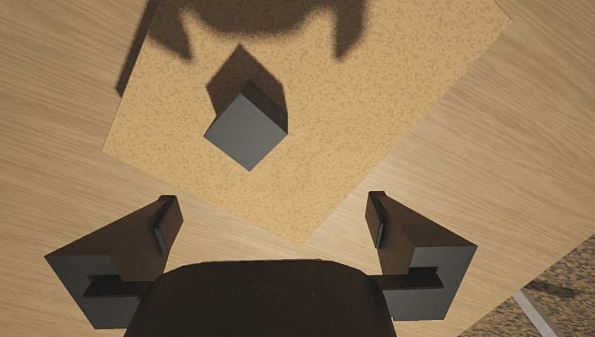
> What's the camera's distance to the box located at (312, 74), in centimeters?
20.8
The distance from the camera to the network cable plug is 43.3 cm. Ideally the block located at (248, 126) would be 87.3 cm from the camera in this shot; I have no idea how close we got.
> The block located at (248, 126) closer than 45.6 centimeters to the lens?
Yep
